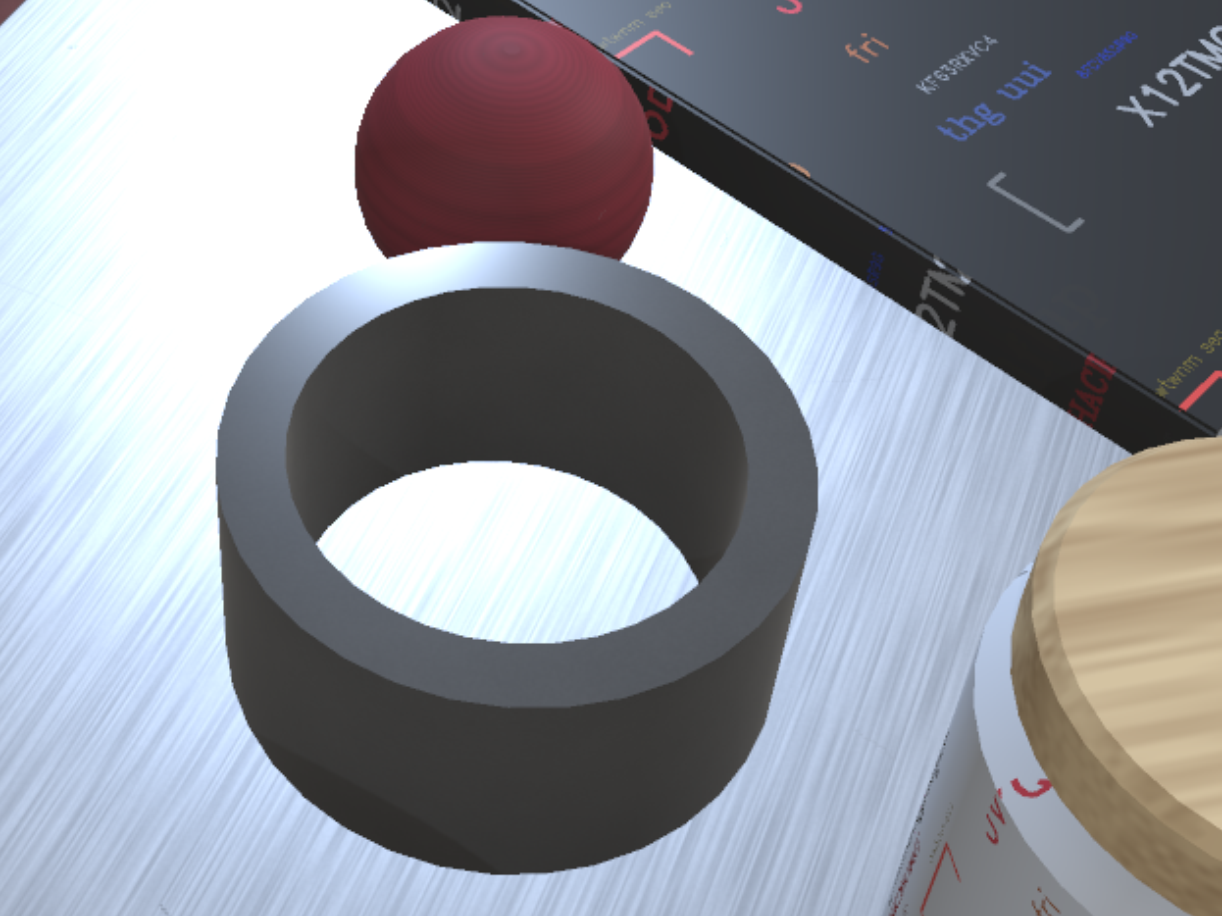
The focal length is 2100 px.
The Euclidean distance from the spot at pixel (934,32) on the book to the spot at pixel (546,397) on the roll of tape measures 14.9 centimeters.
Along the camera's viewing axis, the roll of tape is 39.2 centimeters out.
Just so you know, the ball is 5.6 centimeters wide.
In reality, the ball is 5.6 centimeters wide.
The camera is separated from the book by 47.1 centimeters.
